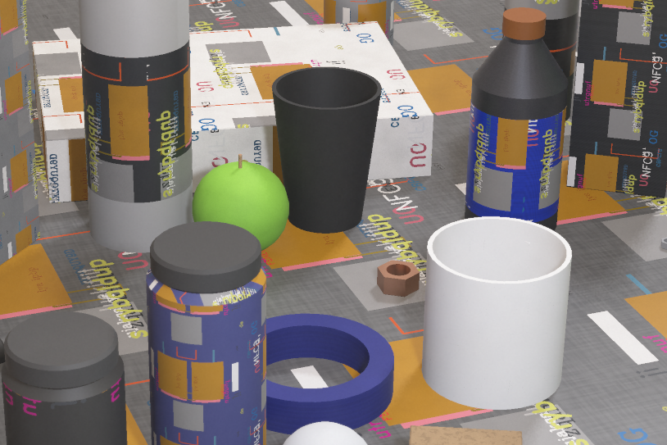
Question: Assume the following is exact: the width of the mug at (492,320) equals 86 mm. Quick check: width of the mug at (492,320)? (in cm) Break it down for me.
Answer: Real size ≈ 8.6 cm, as given
No estimate is needed, so the answer is 8.6 cm.
